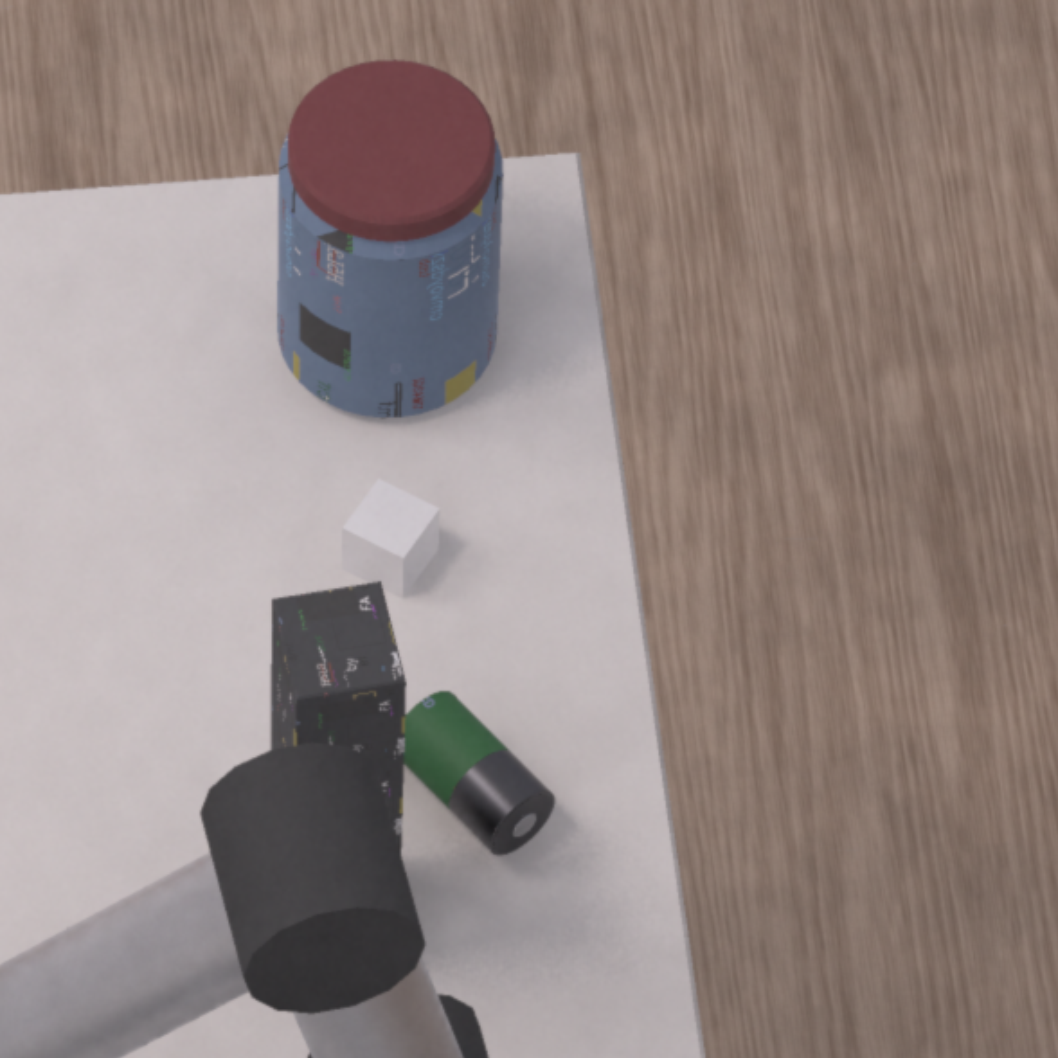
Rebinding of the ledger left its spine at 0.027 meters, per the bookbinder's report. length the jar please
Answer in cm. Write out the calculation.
Distance ≈ 396.8 cm
Edges: (385, 416), (394, 60)
Size in the image = sqrt((394 - 385)^2 + (416 - 60)^2) = 356 px
Focal length ≈ 10040 px
Physical size = distance * size in the image / focal length = 396.8 * 356 / 10040 = 14.1 cm
